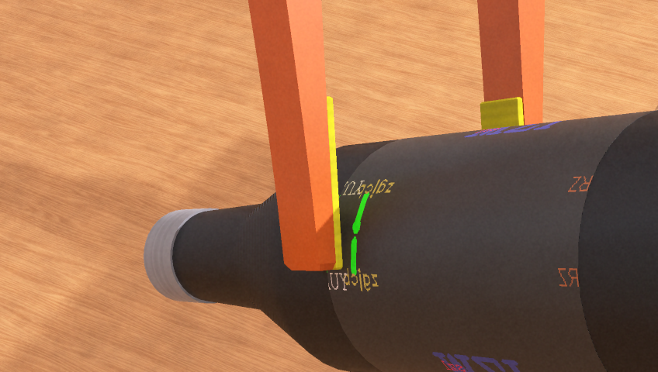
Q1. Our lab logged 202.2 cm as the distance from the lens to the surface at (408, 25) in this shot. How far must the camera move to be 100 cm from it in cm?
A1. That comes to 102.2 cm.

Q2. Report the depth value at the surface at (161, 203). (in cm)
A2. The camera is separated from the surface at (161, 203) by 165.6 cm.

